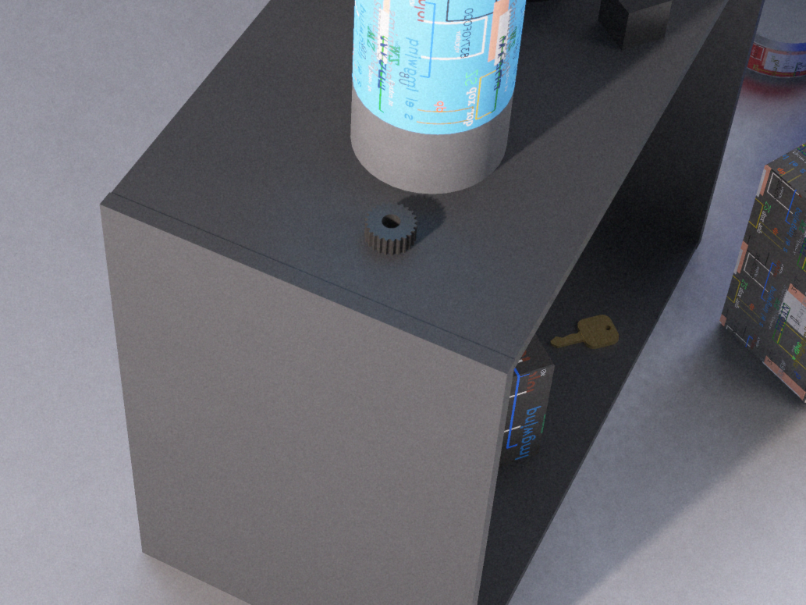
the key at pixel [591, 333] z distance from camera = 117.5 cm.
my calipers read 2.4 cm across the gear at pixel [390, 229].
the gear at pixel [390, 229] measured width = 2.4 cm.
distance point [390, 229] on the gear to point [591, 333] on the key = 39.5 cm.
